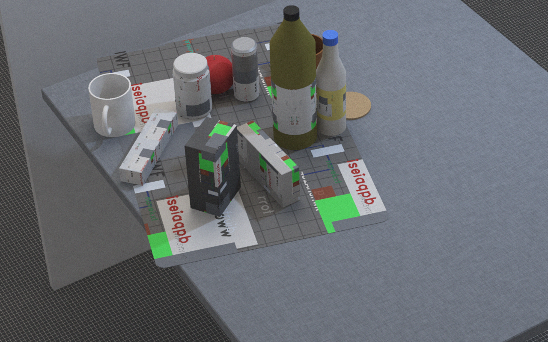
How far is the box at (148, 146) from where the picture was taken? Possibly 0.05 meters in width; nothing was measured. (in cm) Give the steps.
Physical size ~ 5.6 cm
Endpoints: (136, 139), (161, 153)
Size in pixels = sqrt((161 - 136)**2 + (153 - 139)**2) = 29 px
Focal length ~ 1520 px
Depth = focal length * physical size / size in pixels = 1520 * 5.6 / 29 = 293.5 cm
